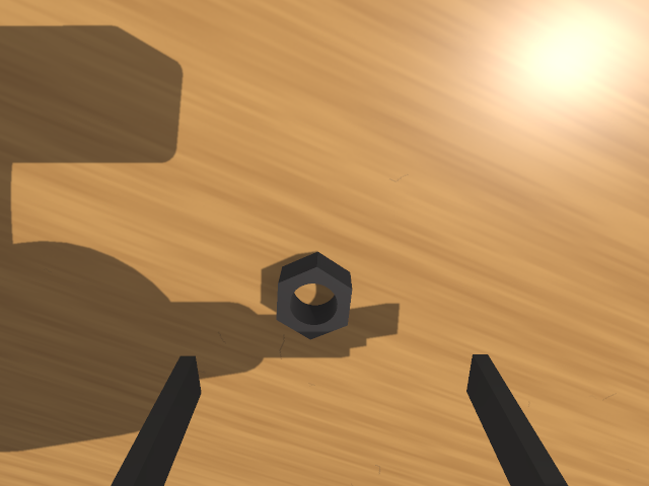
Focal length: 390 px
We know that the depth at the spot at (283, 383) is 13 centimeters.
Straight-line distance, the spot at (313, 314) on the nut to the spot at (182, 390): 4.3 centimeters.
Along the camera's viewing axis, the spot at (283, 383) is 13 centimeters out.
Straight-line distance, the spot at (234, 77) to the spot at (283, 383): 9.5 centimeters.
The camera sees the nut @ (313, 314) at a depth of 11.4 centimeters.
